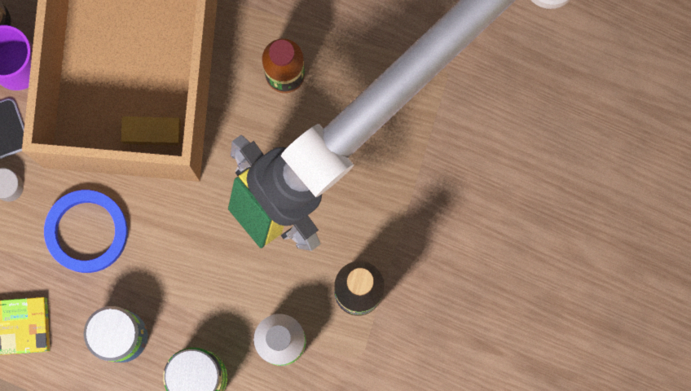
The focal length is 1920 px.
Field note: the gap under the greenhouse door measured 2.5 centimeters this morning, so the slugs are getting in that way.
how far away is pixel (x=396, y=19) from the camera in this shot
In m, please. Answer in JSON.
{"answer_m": 2.47}
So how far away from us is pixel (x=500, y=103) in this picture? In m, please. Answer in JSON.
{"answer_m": 2.46}
